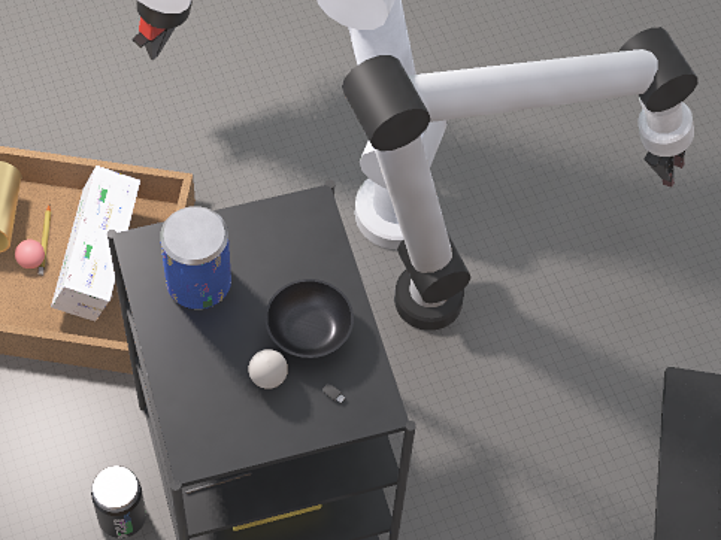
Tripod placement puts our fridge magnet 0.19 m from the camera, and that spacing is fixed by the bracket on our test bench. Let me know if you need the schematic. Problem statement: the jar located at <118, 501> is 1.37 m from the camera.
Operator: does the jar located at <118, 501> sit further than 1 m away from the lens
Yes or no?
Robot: yes
